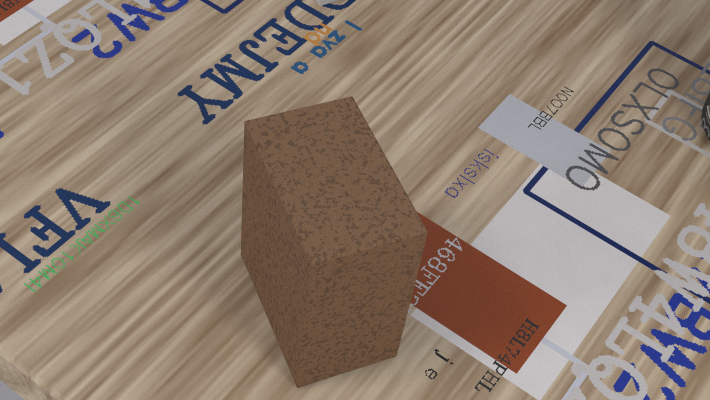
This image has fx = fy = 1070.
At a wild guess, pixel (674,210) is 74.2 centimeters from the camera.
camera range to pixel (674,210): 47.9 centimeters
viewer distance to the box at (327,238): 34.7 centimeters
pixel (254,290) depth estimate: 43 centimeters
